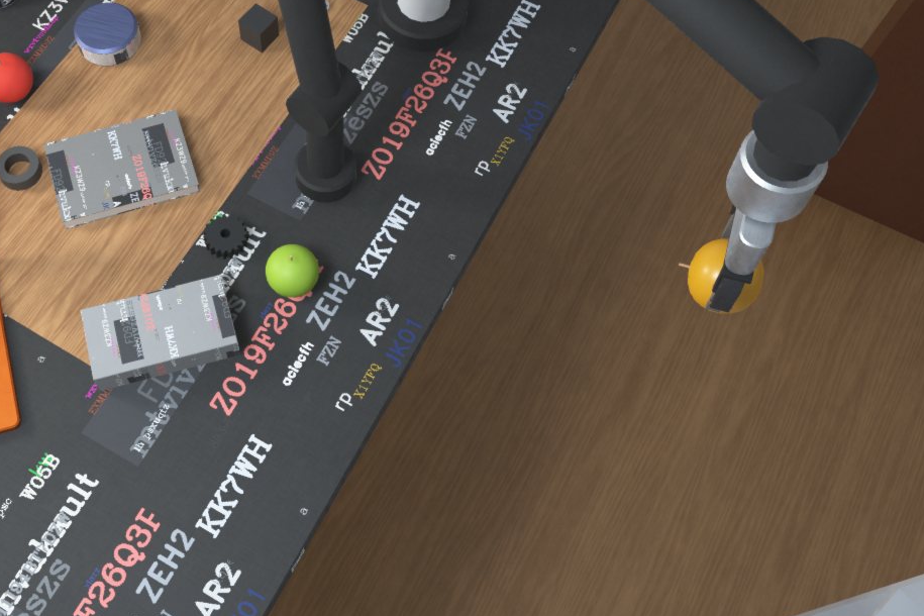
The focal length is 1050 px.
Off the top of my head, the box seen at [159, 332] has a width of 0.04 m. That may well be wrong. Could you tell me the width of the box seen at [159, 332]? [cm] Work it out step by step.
Distance ≈ 120.9 cm
Endpoints: (148, 293), (168, 372)
Apparent size = √((168 − 148)² + (372 − 293)²) = 81 px
True size = distance × apparent size / focal length = 120.9 × 81 / 1050 = 9.3 cm
